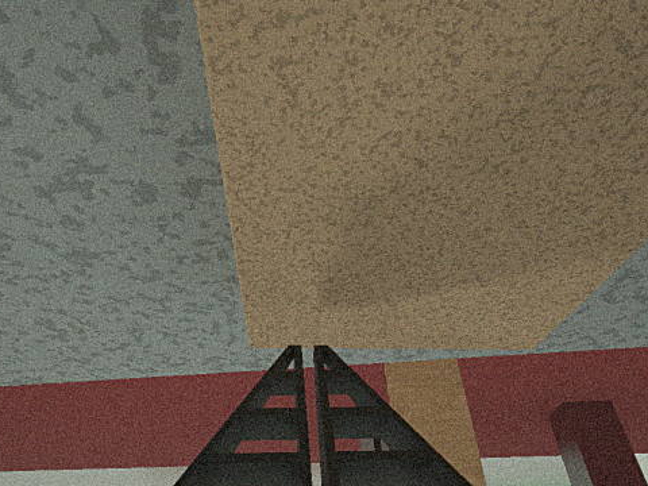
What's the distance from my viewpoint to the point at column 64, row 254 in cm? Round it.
15 cm.
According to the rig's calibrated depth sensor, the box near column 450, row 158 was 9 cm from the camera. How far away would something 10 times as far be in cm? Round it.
90 cm.
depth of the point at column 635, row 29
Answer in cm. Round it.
7 cm.
